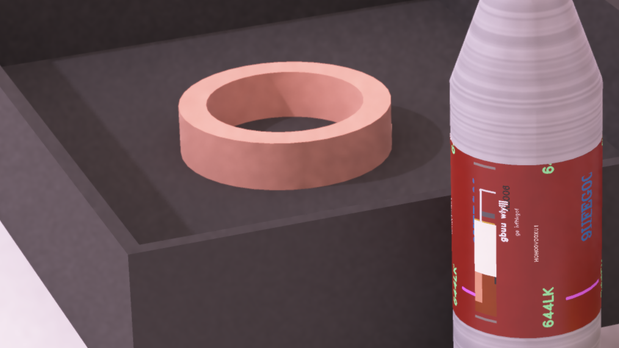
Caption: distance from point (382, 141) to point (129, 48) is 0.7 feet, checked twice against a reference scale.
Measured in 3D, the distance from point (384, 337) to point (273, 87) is 0.9 feet.
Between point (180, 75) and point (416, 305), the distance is 1.2 feet.
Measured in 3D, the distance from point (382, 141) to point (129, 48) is 0.7 feet.
